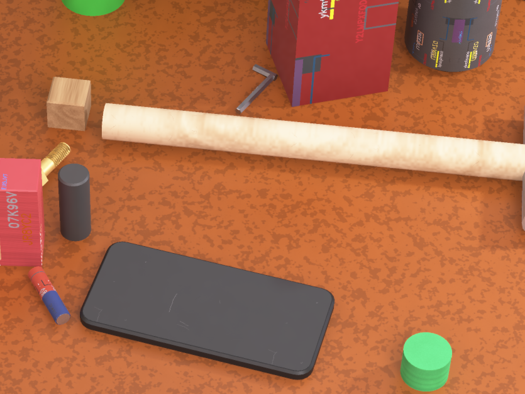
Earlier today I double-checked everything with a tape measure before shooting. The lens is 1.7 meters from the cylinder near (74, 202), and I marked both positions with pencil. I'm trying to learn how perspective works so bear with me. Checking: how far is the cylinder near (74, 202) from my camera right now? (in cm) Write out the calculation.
Depth ≈ 170.0 cm (given)
No estimate is needed, so the answer is 170.0 cm.
